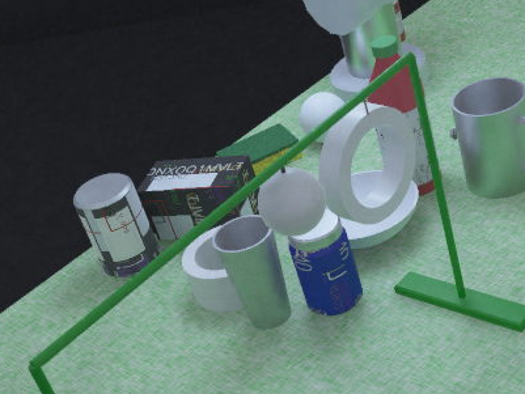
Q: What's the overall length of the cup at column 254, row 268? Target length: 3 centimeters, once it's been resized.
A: Roughly 12 centimeters
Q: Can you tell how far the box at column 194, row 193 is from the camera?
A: Roughly 134 centimeters
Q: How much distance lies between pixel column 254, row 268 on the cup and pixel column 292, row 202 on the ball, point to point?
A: Roughly 27 centimeters
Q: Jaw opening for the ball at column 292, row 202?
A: Roughly 6 centimeters
